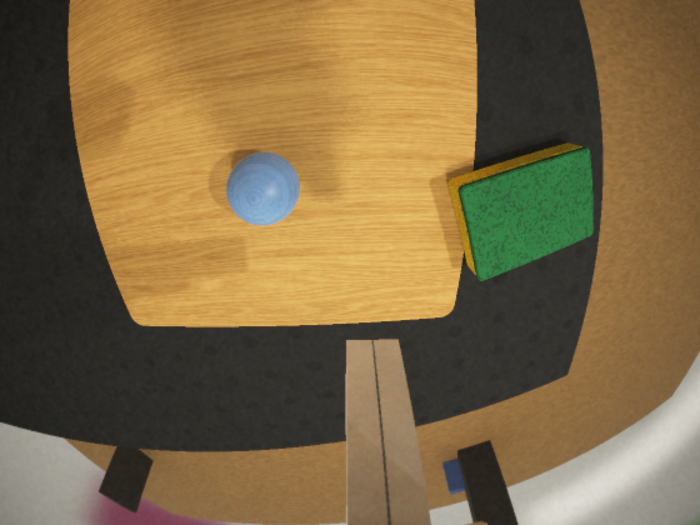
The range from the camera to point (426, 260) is 22 cm.
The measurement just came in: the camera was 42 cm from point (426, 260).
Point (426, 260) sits 42 cm from the camera.
